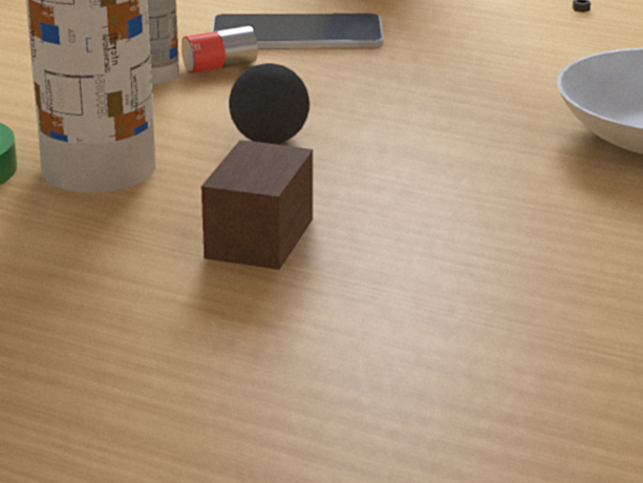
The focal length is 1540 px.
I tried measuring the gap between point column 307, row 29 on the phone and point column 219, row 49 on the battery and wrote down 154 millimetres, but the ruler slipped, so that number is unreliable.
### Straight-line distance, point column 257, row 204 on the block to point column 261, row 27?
453 millimetres

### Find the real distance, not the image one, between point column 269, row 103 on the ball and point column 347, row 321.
263 millimetres

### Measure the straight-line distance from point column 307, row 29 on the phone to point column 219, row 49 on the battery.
119 millimetres

